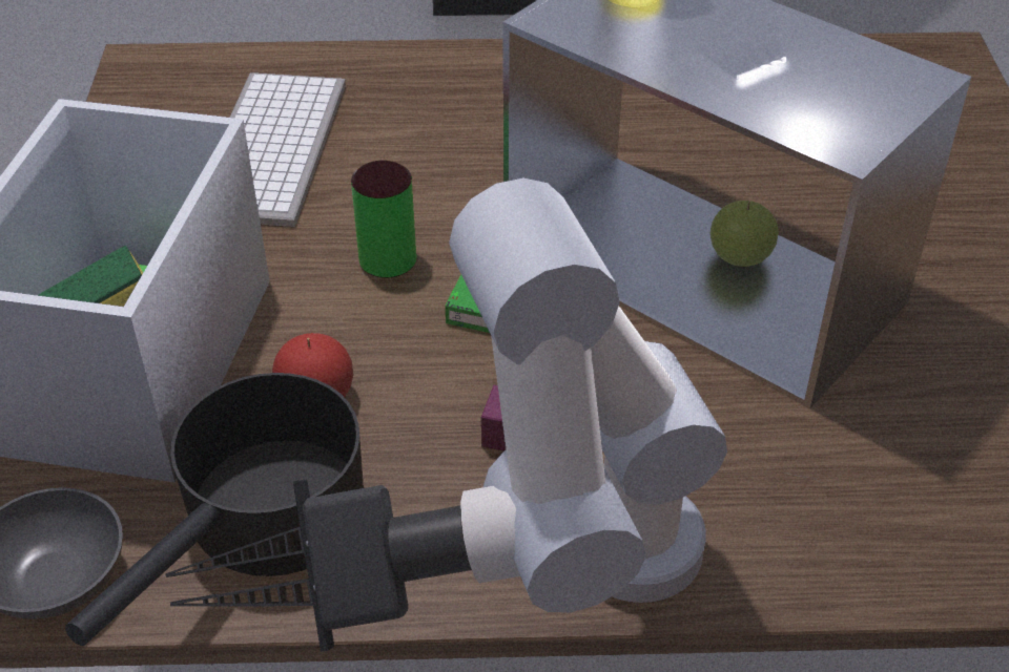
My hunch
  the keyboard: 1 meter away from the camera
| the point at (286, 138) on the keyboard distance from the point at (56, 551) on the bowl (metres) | 0.65 |
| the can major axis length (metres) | 0.13 |
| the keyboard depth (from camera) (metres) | 1.69 |
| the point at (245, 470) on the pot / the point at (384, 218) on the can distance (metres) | 0.32 |
